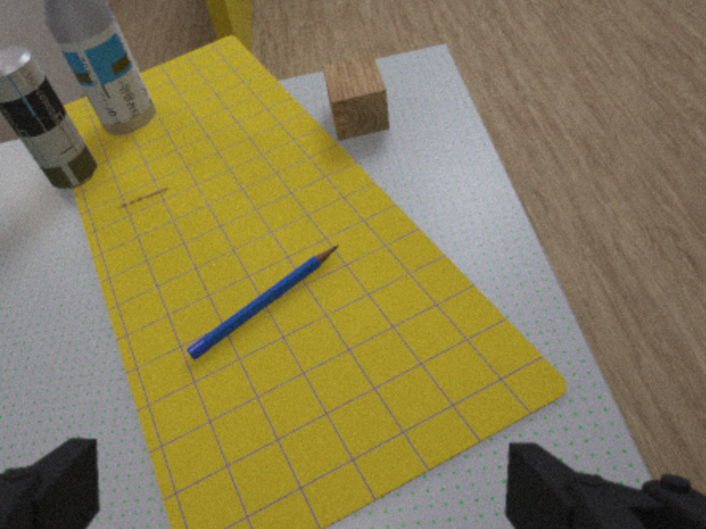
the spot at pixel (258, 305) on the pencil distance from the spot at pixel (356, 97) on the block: 22.9 cm
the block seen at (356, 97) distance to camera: 52.8 cm
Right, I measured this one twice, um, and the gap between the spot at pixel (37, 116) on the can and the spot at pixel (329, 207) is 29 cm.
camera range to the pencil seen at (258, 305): 41.7 cm
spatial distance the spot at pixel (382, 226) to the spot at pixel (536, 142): 117.4 cm
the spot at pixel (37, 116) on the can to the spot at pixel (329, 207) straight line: 29 cm
